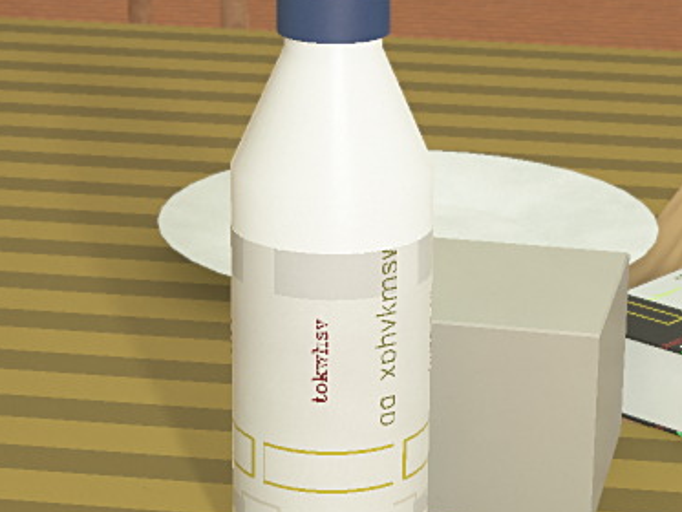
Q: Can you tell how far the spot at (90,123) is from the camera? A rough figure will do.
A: 1.1 m
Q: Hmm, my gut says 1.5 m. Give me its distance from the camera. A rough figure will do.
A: 1.1 m
